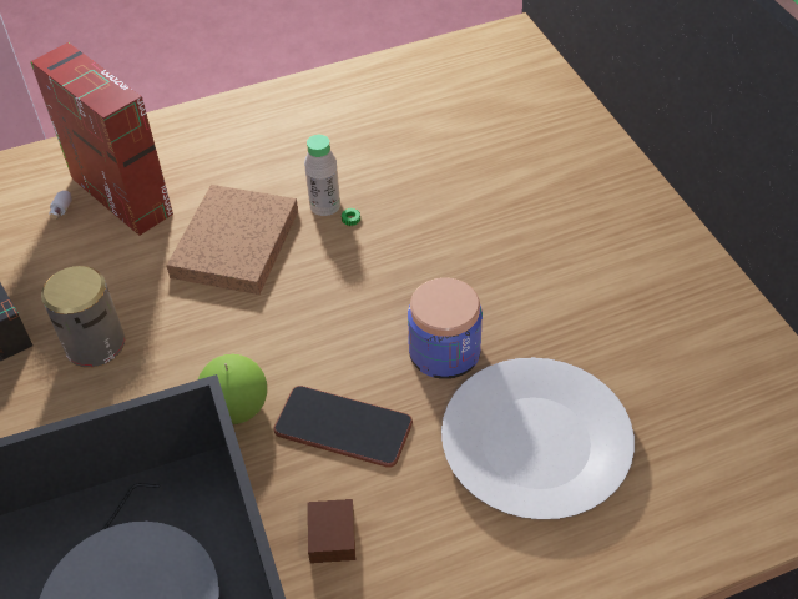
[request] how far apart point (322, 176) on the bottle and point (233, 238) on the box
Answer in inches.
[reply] 5.6 inches
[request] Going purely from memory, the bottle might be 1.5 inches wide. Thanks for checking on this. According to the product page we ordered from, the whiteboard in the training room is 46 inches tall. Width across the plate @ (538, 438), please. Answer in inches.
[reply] 8.3 inches
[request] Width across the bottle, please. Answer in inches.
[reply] 1.6 inches
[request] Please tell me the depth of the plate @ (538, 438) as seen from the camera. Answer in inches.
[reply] 46.8 inches
